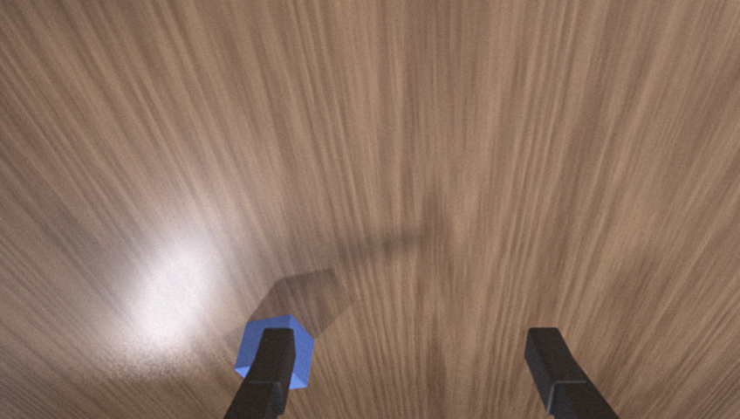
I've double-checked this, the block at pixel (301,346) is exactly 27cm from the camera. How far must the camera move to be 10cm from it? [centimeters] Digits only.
17
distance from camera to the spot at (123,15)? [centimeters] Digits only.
15.3
